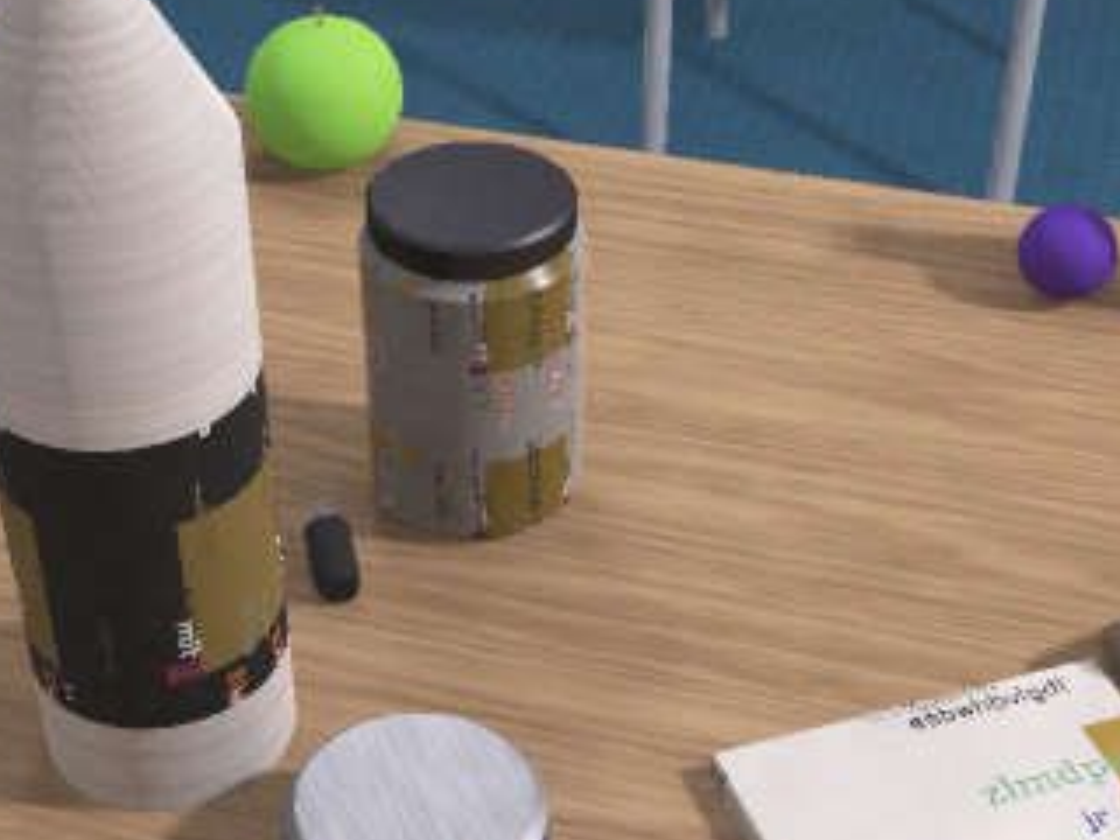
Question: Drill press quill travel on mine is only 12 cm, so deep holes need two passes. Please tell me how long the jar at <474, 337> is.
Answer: 15 cm

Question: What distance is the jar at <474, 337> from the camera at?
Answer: 76.5 cm

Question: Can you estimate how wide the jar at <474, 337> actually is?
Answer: 8 cm

